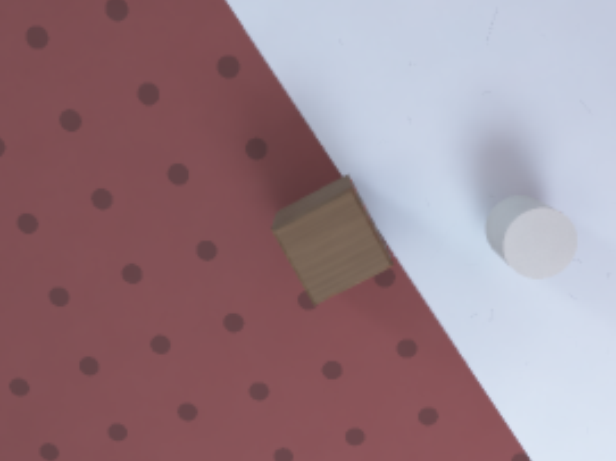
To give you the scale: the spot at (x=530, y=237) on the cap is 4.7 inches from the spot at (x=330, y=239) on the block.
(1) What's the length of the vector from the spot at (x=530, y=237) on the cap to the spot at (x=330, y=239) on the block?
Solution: 4.7 inches
